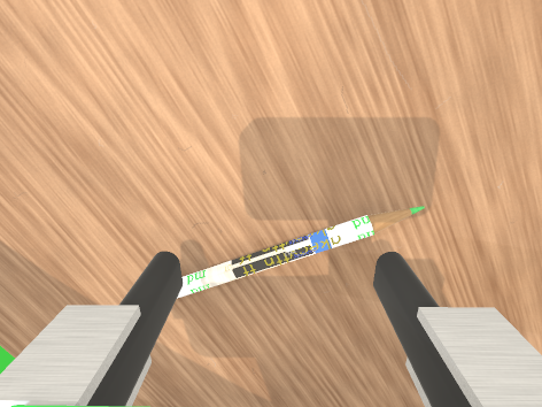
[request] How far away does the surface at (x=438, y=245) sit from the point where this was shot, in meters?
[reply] roughly 0.135 meters
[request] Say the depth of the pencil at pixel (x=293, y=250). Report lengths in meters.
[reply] roughly 0.126 meters
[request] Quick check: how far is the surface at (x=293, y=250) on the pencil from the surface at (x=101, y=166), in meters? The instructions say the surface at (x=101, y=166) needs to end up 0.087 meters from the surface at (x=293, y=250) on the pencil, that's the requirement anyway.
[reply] roughly 0.09 meters
